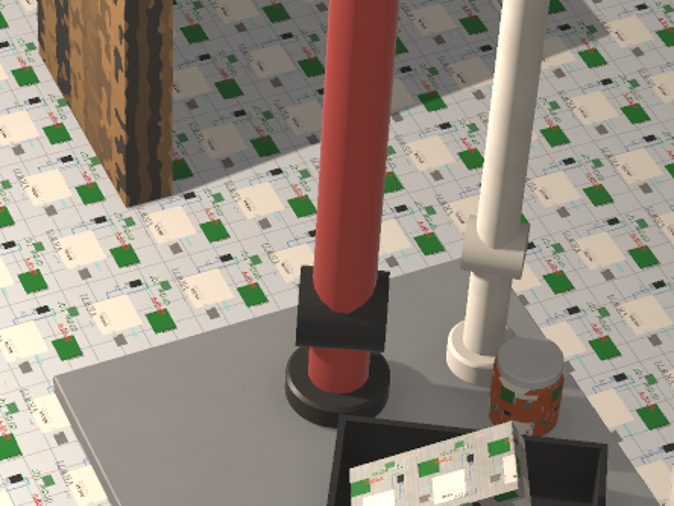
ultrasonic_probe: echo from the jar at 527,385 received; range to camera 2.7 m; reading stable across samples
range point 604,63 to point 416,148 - 0.35 m
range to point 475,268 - 2.7 m
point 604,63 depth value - 4.15 m
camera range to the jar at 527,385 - 2.7 m
